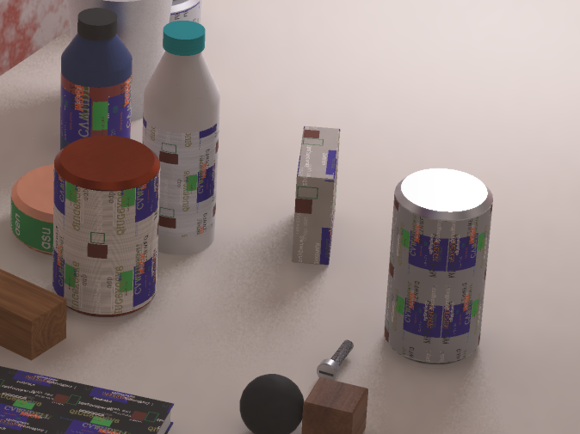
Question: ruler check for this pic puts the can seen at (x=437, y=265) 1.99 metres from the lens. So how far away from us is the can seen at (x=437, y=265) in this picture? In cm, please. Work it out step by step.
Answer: Distance = 199.0 cm (as stated)
So the depth is 199.0 cm.
